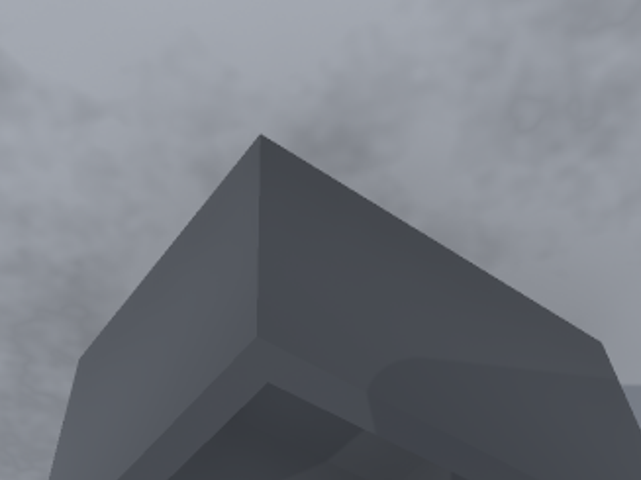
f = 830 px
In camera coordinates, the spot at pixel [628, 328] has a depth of 20.3 cm.
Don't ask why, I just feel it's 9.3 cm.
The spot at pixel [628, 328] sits 20.3 cm from the camera.
